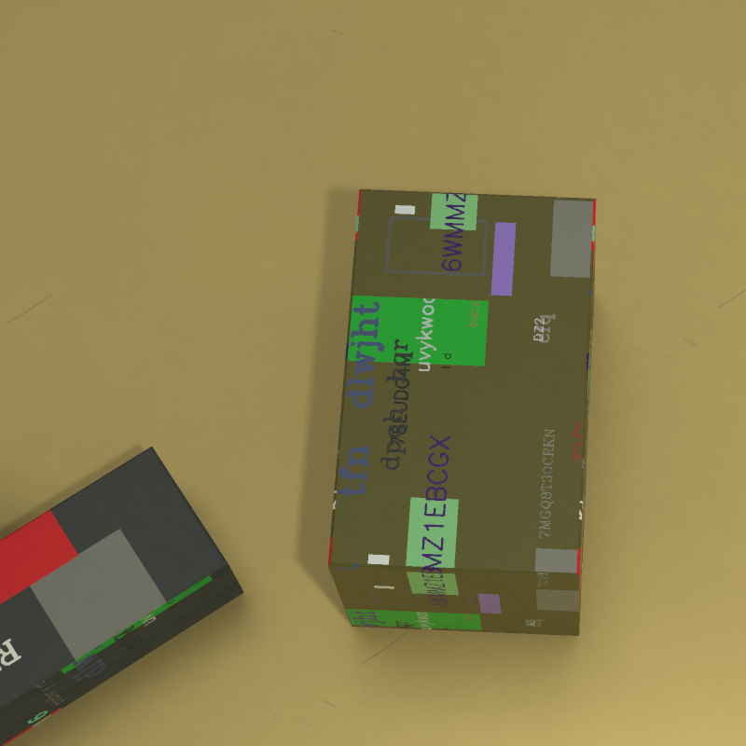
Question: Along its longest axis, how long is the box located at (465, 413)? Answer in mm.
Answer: roughly 133 mm

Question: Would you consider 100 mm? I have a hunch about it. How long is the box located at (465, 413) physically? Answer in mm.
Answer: roughly 133 mm

